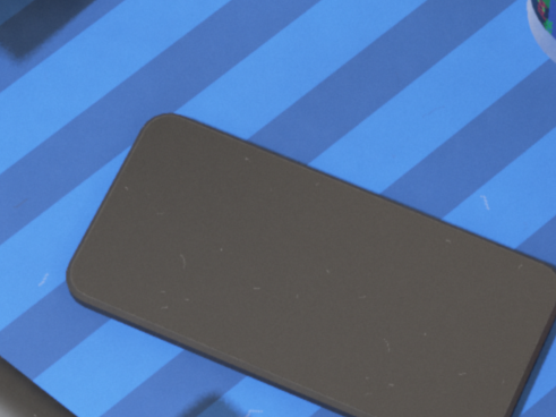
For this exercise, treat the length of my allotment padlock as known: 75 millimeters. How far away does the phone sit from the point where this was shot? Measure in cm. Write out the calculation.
Physical span ~ 14.4 cm
Edge pixels: (104, 196), (529, 375)
Span in the image = sqrt((529 - 104)**2 + (375 - 196)**2) = 461 px
Focal length ~ 2620 px
Depth = focal length * physical span / span in the image = 2620 * 14.4 / 461 = 81.8 cm
